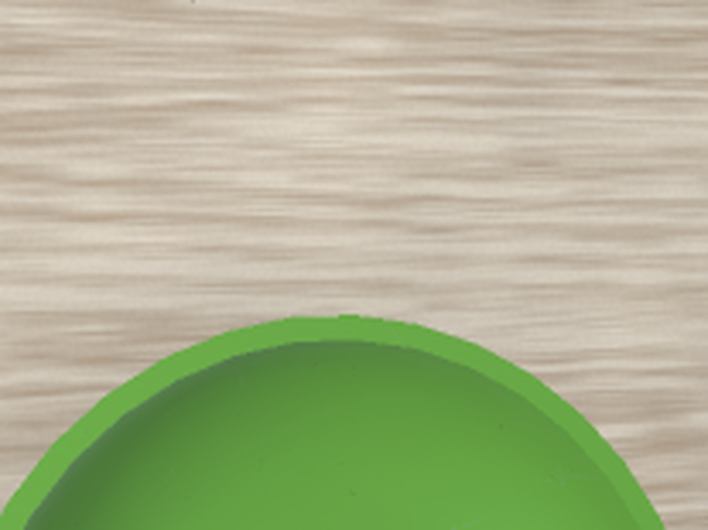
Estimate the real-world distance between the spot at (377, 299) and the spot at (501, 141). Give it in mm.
31 mm
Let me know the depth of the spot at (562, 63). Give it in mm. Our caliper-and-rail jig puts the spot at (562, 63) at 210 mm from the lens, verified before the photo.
210 mm
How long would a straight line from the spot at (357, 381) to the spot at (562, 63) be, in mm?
63 mm
